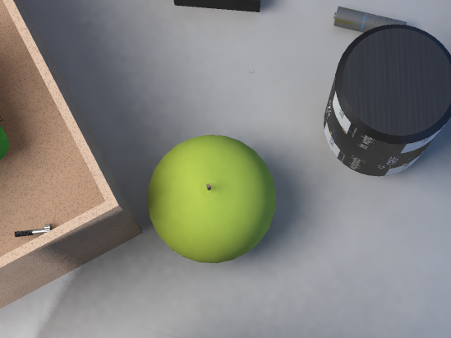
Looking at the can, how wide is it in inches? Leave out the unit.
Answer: 3
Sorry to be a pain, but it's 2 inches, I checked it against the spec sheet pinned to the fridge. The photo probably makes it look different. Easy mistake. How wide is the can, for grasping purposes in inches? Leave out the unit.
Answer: 2
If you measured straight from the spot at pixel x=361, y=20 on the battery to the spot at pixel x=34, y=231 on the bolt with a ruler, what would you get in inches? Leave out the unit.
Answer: 8
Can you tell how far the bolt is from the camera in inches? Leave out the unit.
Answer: 18
